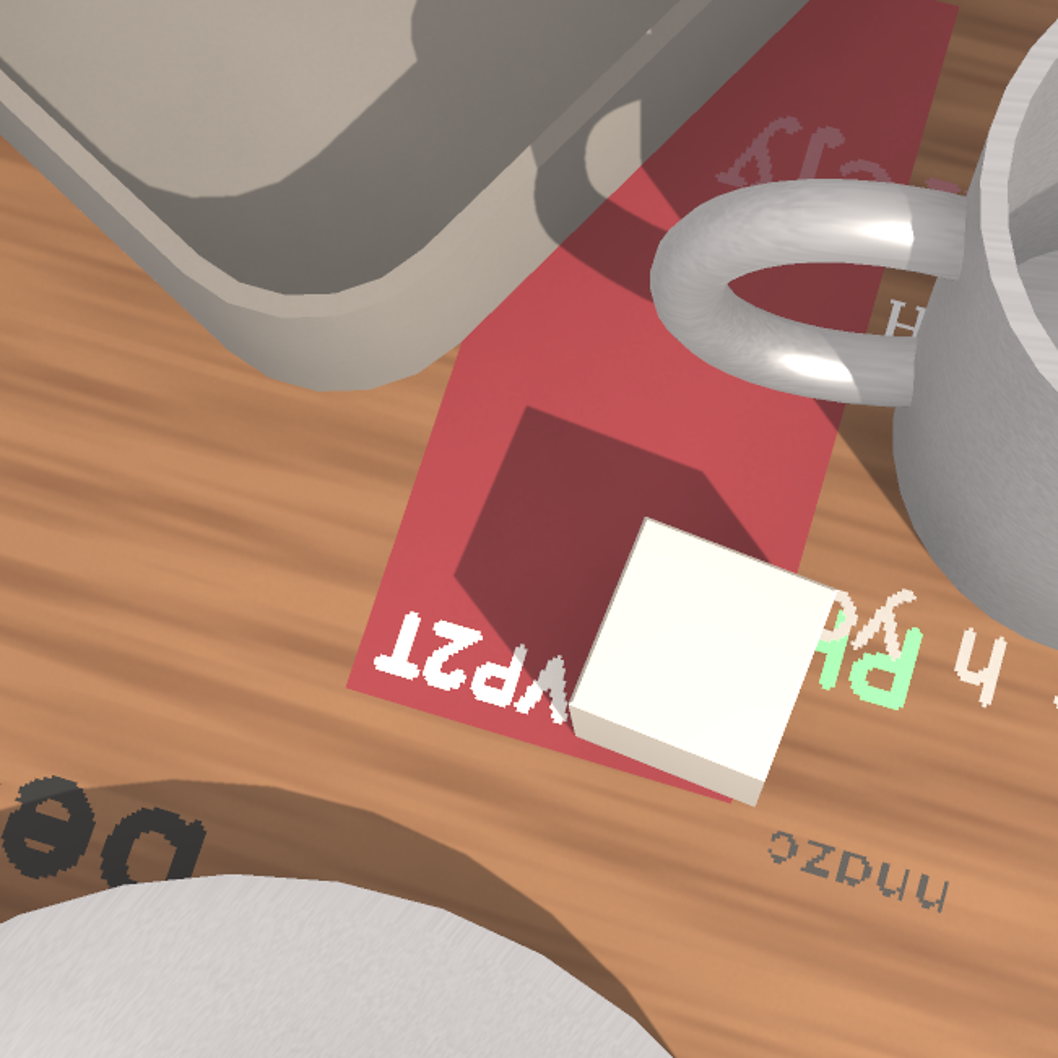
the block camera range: 11 inches
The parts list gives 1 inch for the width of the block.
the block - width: 1 inch
